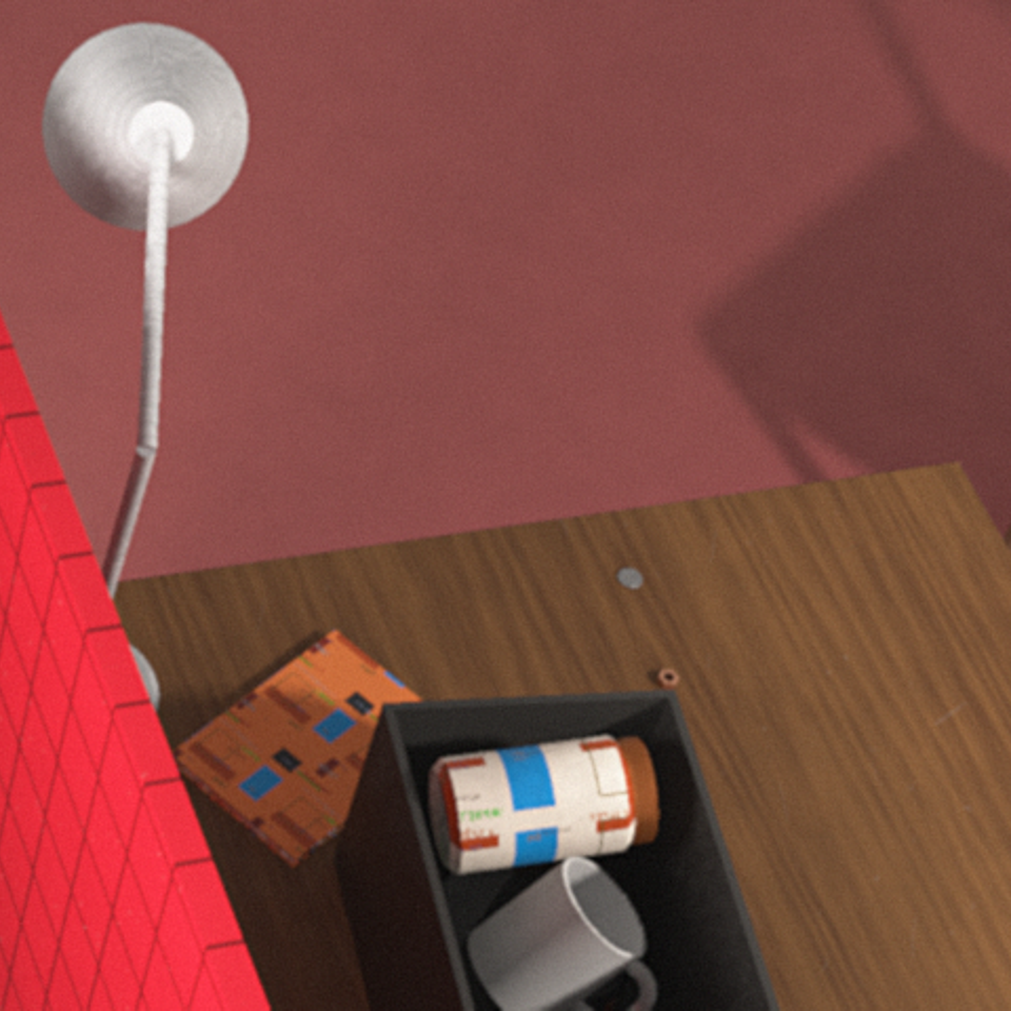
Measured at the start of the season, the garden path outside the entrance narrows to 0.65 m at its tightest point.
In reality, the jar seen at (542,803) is 0.07 m wide.
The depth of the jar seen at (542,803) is 2.37 m.
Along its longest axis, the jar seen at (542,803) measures 0.14 m.
